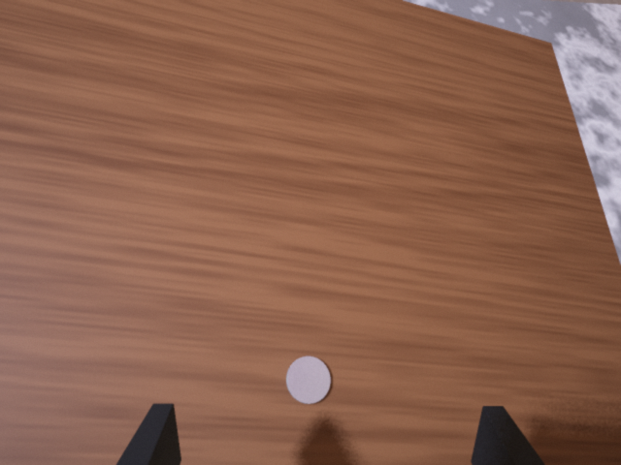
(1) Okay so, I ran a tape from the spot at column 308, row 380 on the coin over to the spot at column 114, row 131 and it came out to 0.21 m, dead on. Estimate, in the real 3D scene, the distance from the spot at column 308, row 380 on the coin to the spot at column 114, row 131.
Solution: 0.21 m
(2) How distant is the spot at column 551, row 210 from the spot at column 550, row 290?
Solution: roughly 0.077 m
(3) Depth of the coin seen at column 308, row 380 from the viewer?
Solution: roughly 0.243 m
